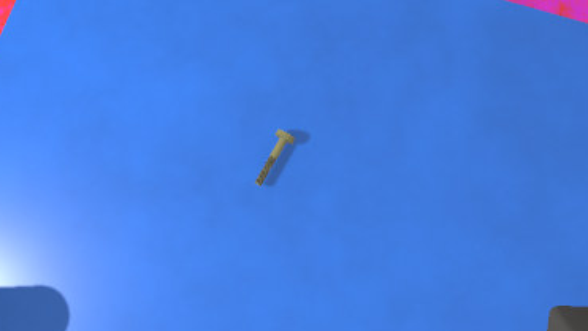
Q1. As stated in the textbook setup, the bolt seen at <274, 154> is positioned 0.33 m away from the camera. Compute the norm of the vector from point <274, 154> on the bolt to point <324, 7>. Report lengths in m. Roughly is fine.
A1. 0.09 m

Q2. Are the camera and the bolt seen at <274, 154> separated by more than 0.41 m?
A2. nope

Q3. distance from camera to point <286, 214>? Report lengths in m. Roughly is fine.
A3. 0.33 m

